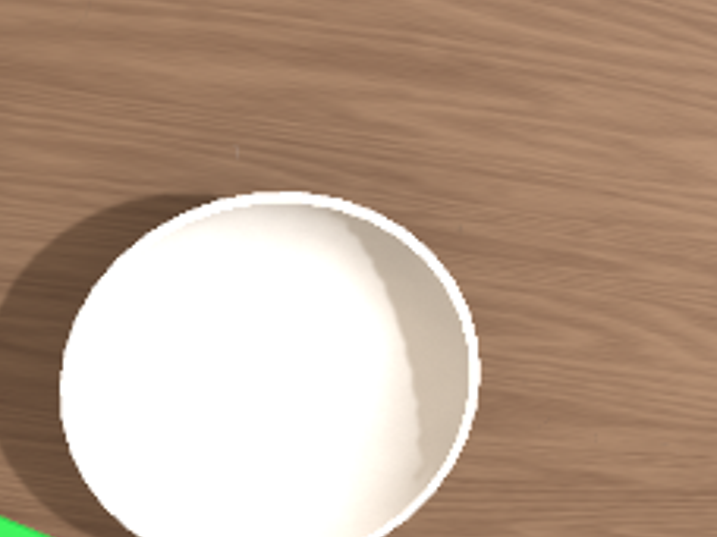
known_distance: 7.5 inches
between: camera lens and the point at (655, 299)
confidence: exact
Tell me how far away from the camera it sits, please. 7.5 inches.
